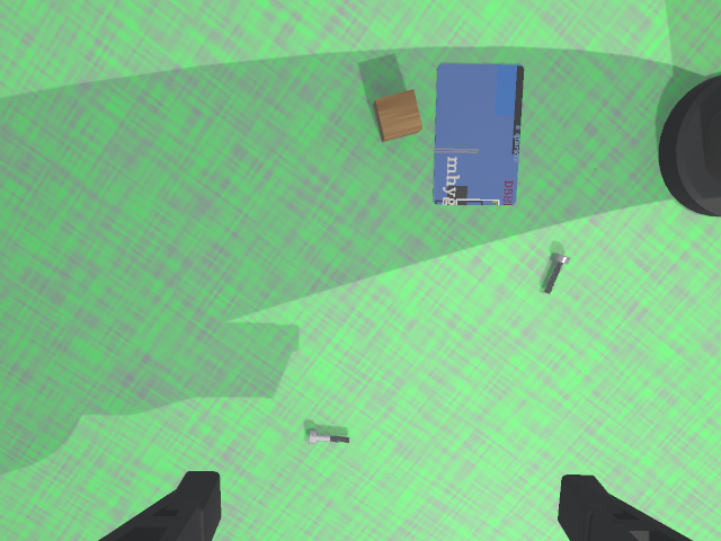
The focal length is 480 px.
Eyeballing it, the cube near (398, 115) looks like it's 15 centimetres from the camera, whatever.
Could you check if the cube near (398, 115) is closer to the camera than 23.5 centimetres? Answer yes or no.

No

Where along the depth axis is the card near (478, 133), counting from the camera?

About 30.4 centimetres

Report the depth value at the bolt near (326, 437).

About 33.2 centimetres

